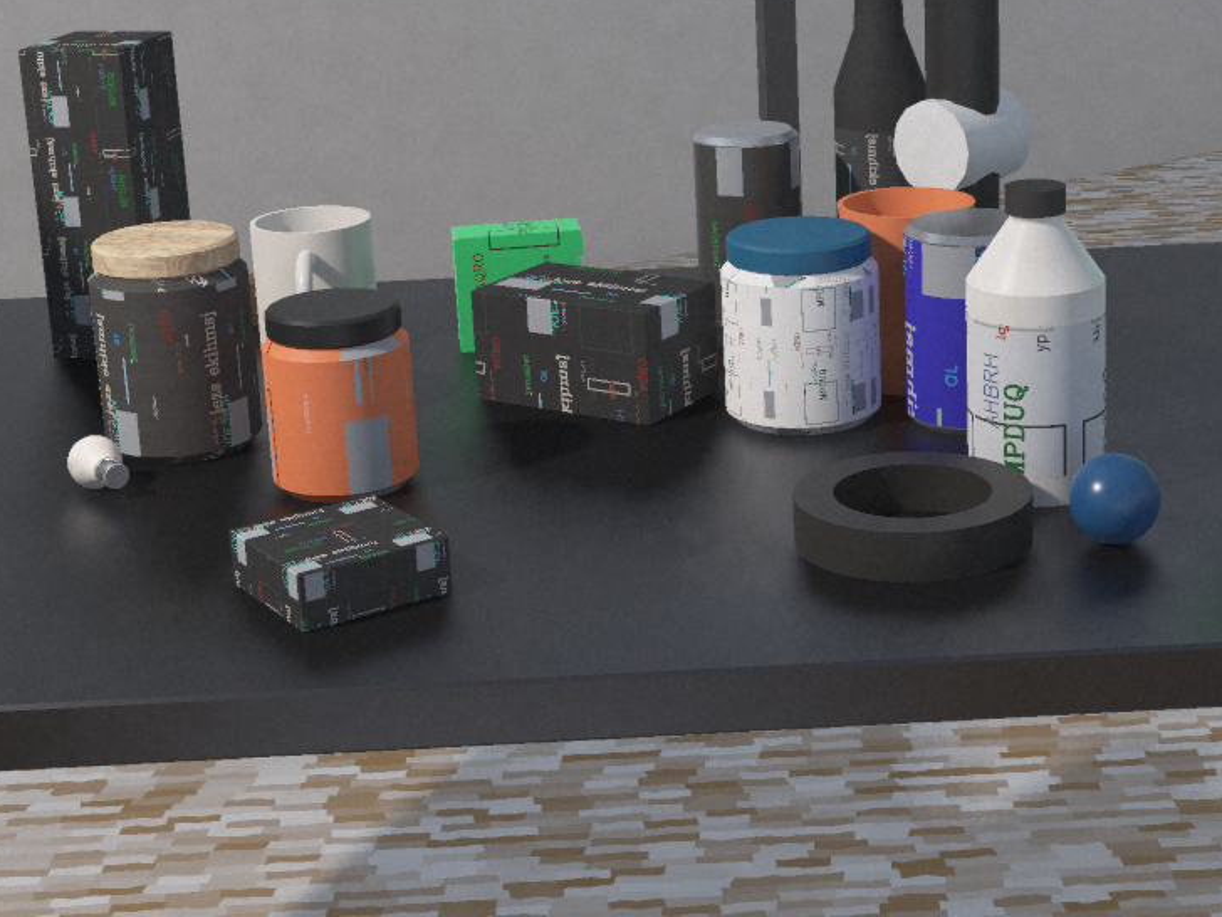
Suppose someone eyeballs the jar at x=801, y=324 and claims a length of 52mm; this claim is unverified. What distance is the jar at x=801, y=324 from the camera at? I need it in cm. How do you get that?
Actual span ≈ 11.9 cm
Edges: (798, 217), (803, 433)
Span in the image = √((803 - 798)² + (433 - 217)²) = 216 px
Focal length ≈ 2440 px
Depth = focal length · actual span / span in the image = 2440 · 11.9 / 216 = 134.4 cm
